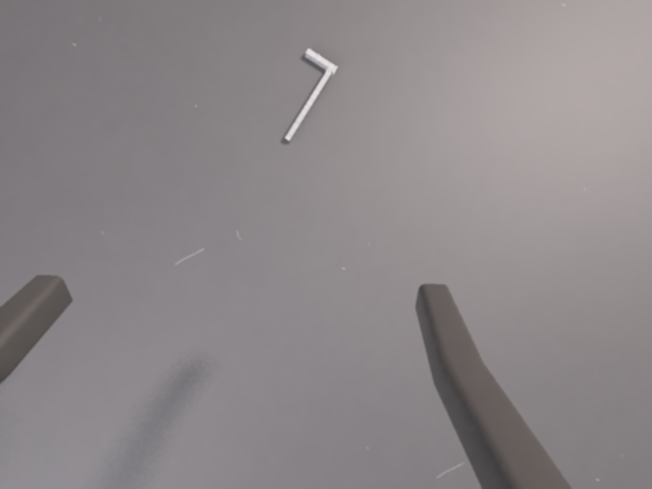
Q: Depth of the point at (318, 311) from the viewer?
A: around 22.6 cm
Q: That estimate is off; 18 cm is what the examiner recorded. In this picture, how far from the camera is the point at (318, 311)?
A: 18 cm
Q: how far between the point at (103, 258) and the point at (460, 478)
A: around 19.3 cm
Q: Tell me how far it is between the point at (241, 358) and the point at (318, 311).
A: around 4.1 cm
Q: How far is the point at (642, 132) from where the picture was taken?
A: around 18.1 cm
